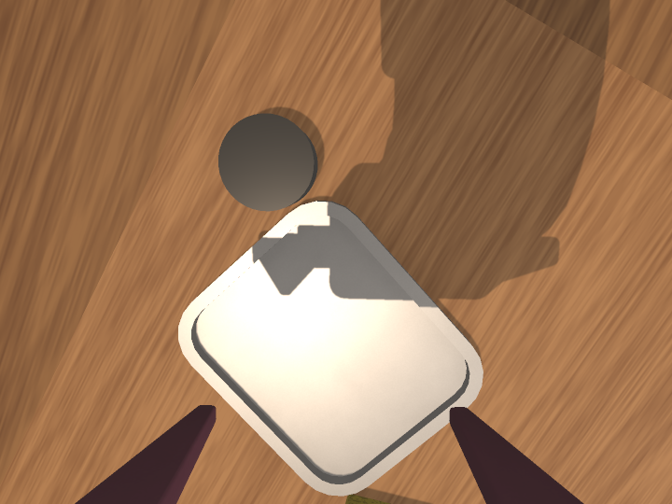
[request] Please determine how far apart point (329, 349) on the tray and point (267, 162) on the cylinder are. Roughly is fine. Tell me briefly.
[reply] I'd say 11cm.
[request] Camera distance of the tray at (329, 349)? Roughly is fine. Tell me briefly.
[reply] Depth: 26cm.
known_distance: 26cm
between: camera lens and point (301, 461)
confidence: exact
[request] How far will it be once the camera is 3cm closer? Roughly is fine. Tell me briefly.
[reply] It works out to 23cm.
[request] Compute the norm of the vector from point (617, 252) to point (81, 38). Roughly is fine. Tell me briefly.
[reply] Straight line: 30cm.
